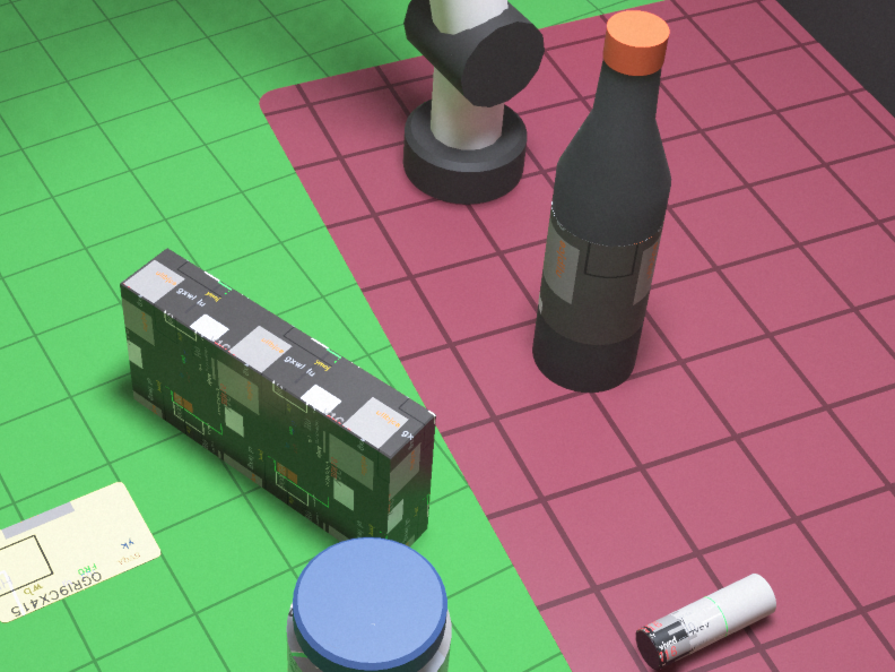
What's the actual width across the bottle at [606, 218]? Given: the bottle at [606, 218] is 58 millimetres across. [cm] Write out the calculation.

Real span ≈ 5.8 cm (given)
So the width is 5.8 cm.
